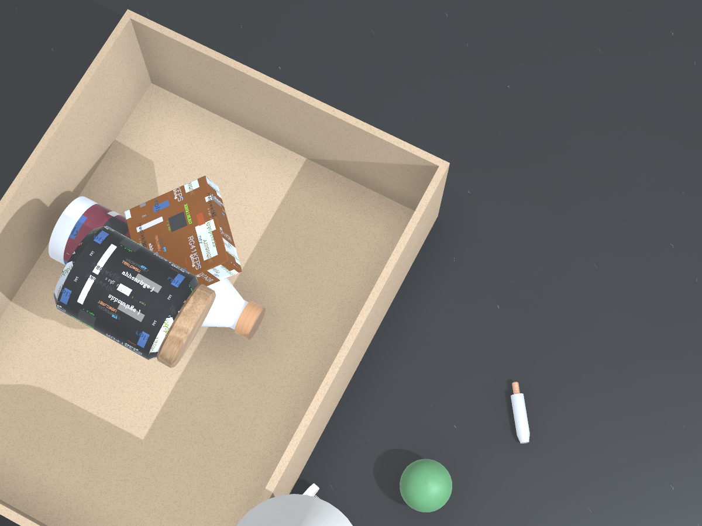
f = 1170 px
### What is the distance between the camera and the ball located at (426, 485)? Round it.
The ball located at (426, 485) sits 0.94 meters from the camera.

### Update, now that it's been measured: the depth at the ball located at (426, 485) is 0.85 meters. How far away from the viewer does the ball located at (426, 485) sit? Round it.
The camera sees the ball located at (426, 485) at a depth of 0.85 meters.

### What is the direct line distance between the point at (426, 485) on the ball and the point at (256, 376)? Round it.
Measured in 3D, the distance from the point at (426, 485) on the ball to the point at (256, 376) is 0.16 meters.

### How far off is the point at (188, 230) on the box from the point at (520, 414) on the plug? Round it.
Measured in 3D, the distance from the point at (520, 414) on the plug to the point at (188, 230) on the box is 0.29 meters.

